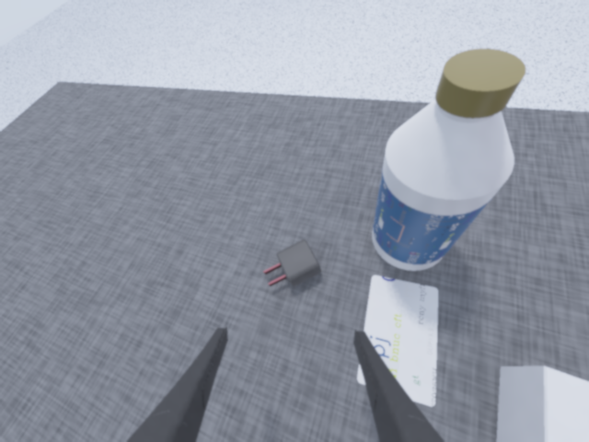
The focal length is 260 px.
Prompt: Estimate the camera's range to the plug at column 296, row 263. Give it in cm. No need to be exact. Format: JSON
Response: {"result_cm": 23}

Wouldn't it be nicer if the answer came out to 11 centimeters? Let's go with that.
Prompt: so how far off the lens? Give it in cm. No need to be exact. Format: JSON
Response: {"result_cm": 23}

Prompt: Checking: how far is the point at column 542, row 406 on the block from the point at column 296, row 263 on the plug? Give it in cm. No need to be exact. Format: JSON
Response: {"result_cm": 17}

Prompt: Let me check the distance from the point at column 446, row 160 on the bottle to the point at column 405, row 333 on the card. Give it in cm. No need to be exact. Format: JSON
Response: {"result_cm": 14}

